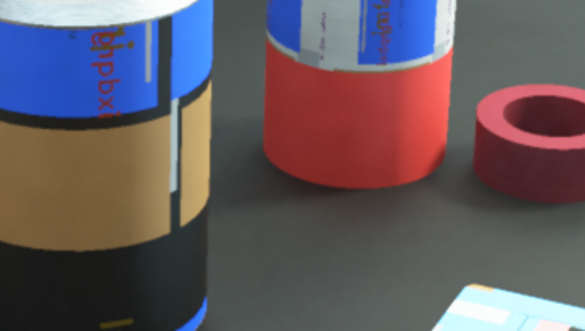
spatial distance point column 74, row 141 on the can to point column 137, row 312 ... 2.2 inches
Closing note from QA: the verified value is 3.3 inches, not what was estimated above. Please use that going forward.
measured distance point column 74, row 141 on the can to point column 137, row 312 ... 3.3 inches
